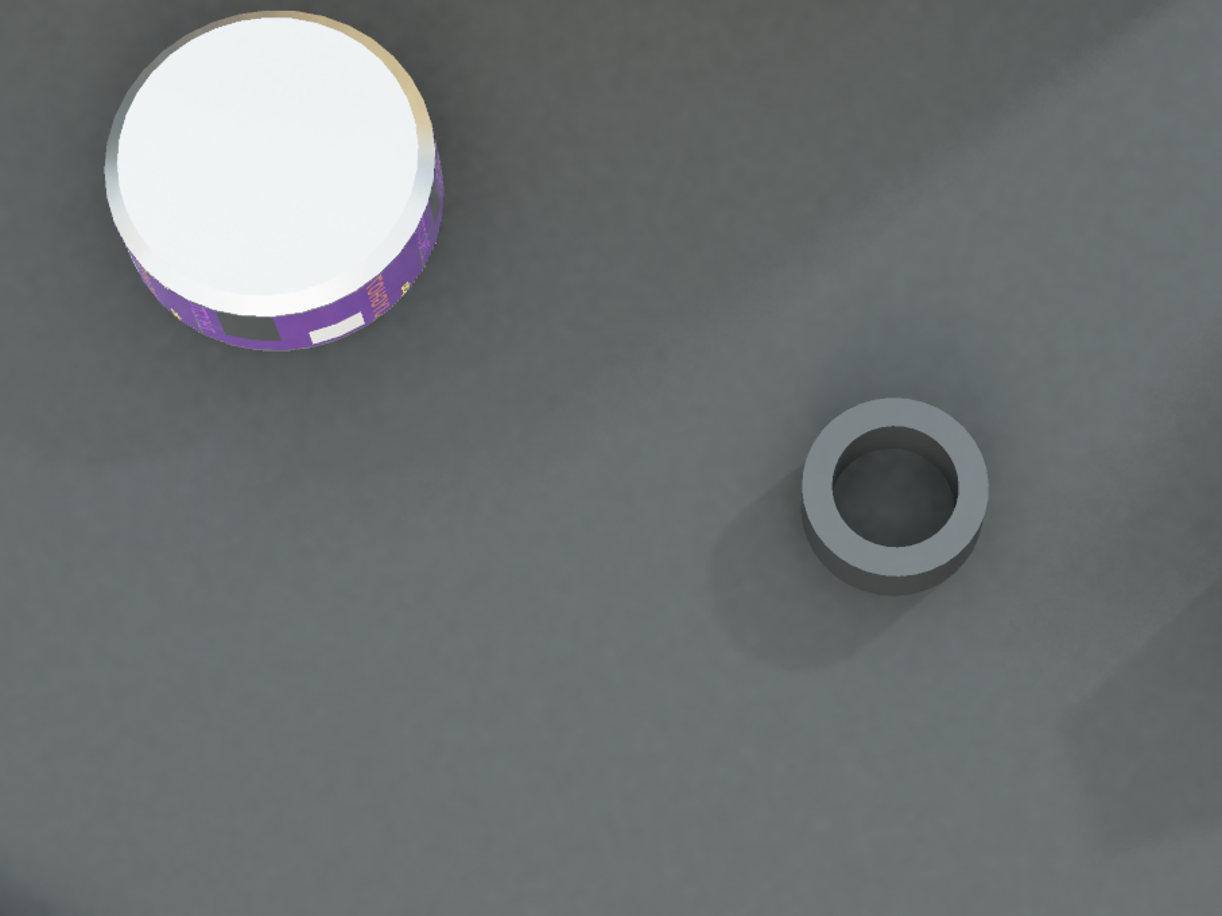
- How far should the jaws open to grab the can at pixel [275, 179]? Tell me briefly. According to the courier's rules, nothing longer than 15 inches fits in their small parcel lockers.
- Just about 3.3 inches.
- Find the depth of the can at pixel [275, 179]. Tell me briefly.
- About 33.5 inches from the camera.
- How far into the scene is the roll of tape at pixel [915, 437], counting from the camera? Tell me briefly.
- Close to 33.5 inches.
